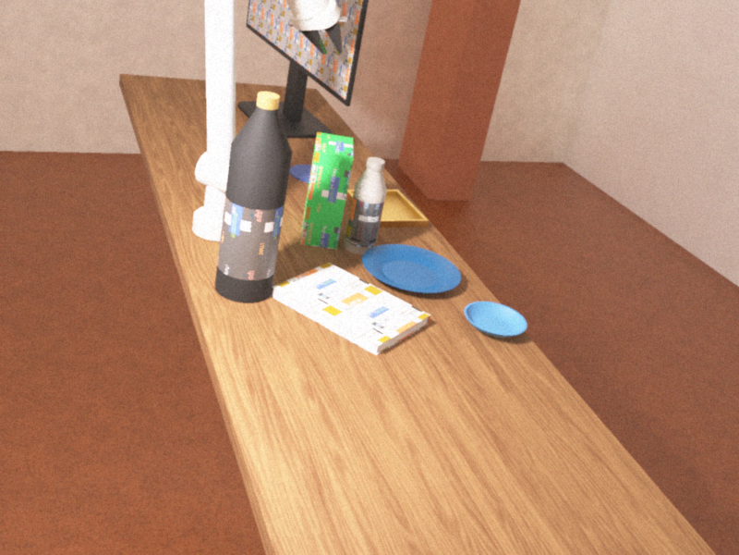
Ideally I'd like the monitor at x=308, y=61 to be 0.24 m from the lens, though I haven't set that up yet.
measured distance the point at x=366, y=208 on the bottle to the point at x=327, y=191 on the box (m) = 0.072
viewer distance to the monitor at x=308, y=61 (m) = 1.978
